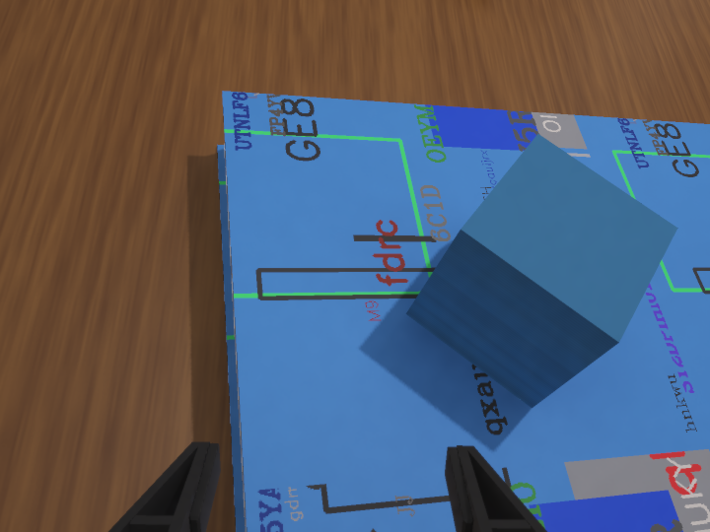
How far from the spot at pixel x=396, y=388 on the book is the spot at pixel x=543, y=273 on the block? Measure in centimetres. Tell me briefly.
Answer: Looks like 4.4 cm.
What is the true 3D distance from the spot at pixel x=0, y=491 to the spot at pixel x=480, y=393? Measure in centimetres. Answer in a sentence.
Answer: The distance is about 10.9 cm.
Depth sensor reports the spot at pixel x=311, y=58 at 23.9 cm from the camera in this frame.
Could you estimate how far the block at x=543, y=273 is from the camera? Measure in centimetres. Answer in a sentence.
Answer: The depth is 13.3 cm.
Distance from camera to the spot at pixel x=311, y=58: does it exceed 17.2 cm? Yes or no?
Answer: yes
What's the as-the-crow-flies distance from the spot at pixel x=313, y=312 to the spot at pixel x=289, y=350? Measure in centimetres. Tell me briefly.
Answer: 1.1 cm
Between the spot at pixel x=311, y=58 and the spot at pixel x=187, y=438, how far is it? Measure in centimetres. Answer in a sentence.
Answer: I get 14.2 cm.
